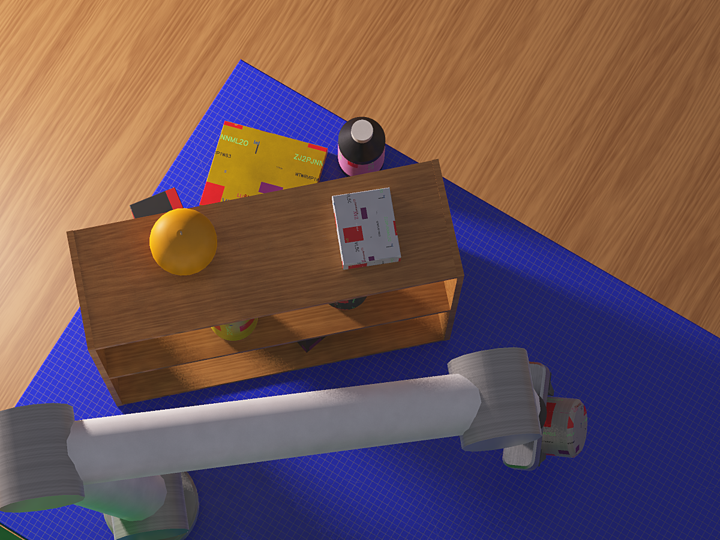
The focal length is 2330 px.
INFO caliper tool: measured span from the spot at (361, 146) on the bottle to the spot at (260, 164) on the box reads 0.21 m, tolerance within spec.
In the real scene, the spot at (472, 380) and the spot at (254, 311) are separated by 0.34 m, point to point.
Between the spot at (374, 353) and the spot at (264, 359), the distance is 0.18 m.
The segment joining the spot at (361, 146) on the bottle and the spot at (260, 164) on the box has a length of 0.21 m.
